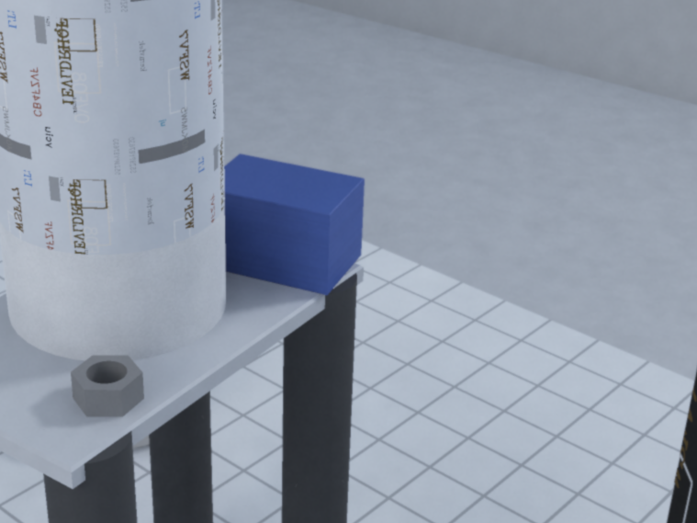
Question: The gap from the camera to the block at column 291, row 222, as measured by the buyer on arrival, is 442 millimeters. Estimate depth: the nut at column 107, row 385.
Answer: about 378 millimeters

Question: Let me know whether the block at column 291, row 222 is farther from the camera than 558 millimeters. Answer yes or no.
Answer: no

